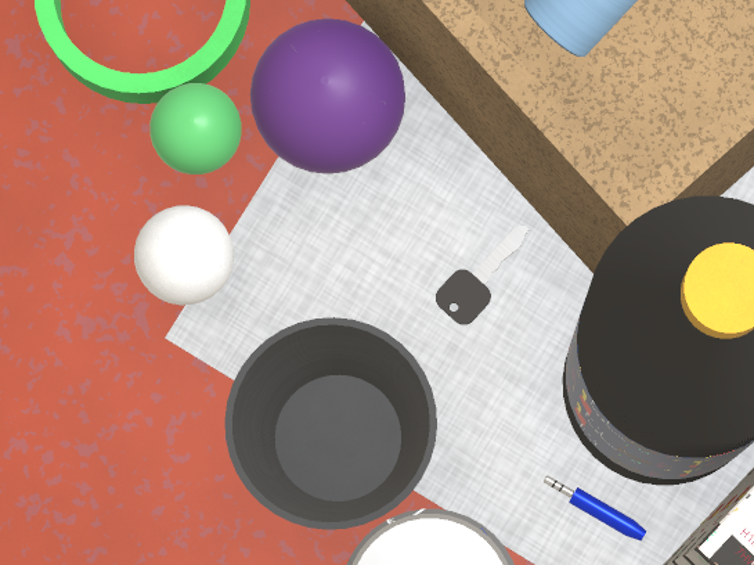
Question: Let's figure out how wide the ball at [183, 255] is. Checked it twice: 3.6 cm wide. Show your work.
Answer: Real size = 3.6 cm (from the question)
No estimate is needed, so the answer is 3.6 cm.
